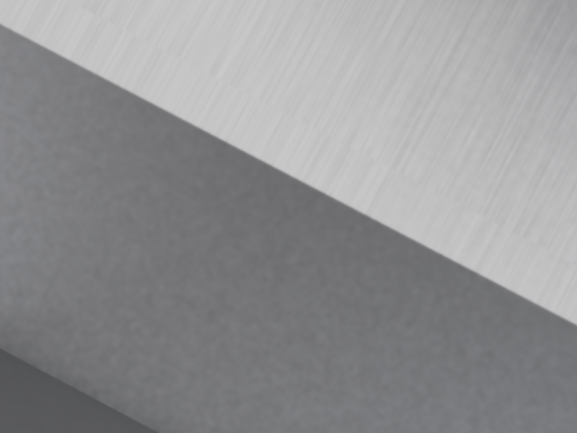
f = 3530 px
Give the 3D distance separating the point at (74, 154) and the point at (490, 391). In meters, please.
Around 0.086 meters.
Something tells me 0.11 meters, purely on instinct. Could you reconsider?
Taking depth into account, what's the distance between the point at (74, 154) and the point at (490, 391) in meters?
Around 0.086 meters.
